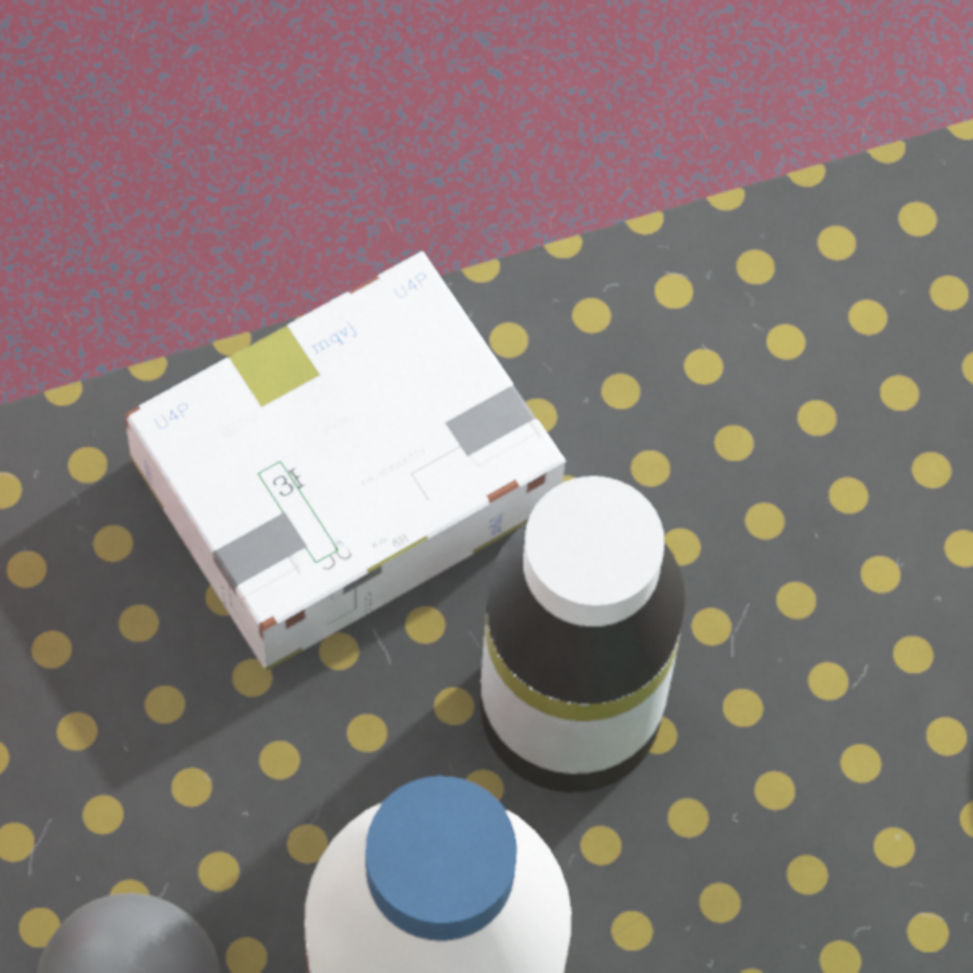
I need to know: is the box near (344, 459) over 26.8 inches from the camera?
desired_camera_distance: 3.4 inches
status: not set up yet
yes
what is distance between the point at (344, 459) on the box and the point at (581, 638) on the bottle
Somewhere around 4.1 inches.
